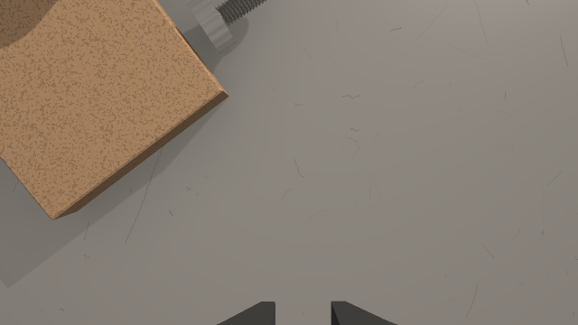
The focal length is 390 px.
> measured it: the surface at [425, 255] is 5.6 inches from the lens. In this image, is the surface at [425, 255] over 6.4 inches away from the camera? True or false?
false
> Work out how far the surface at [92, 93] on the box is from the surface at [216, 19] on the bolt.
1.7 inches
